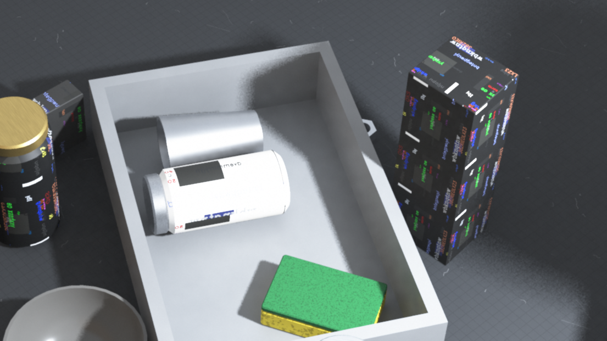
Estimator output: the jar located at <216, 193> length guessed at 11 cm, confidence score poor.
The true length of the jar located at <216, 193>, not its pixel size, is 14 cm.
